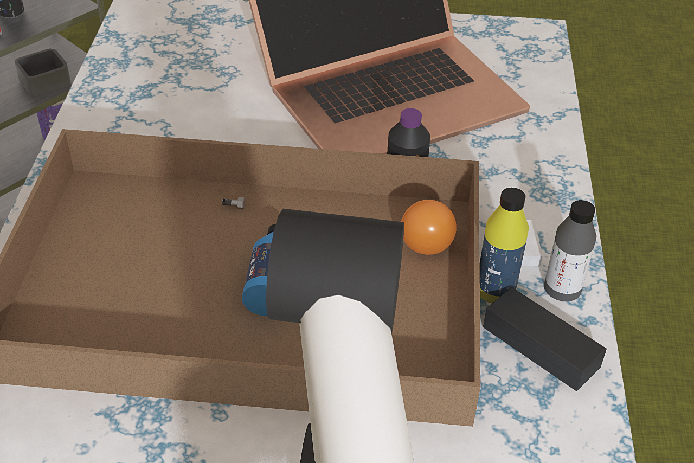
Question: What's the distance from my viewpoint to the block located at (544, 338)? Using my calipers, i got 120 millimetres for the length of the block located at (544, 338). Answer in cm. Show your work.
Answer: Physical size ~ 12.0 cm (given)
Opposite edges: (492, 303), (595, 372)
Size in the image = sqrt((595 - 492)**2 + (372 - 303)**2) = 124 px
Focal length ~ 980 px
Distance = focal length * physical size / size in the image = 980 * 12.0 / 124 = 94.8 cm
